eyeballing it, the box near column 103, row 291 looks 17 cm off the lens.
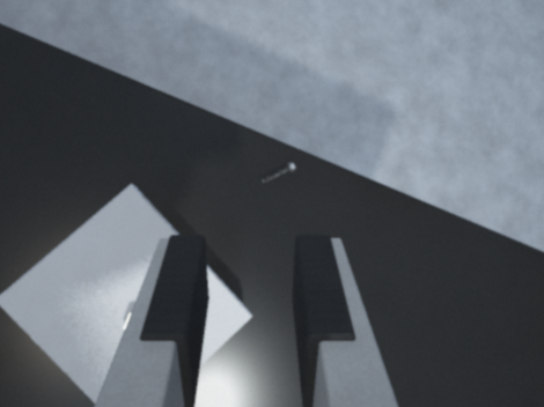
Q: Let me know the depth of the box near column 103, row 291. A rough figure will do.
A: 19 cm
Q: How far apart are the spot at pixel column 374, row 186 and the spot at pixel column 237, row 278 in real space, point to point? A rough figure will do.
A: 9 cm
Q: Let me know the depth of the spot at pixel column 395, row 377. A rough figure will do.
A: 25 cm
